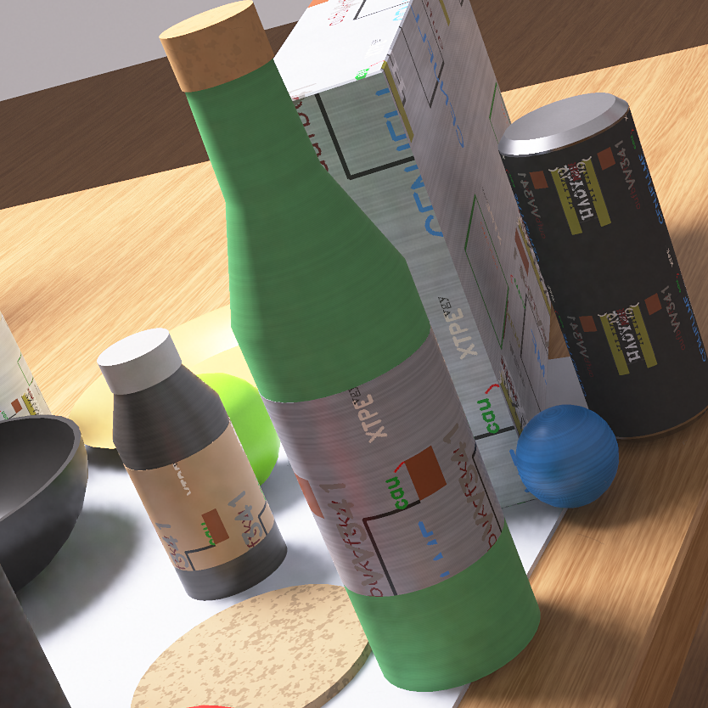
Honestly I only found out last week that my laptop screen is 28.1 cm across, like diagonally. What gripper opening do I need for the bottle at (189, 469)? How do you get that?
Distance from the camera ≈ 66.7 cm
Opposite edges: (135, 487), (238, 439)
Span in the image = √((238 - 135)² + (487 - 439)²) = 114 px
Focal length ≈ 1680 px
Real span = distance from the camera · span in the image / focal length = 66.7 · 114 / 1680 = 4.5 cm
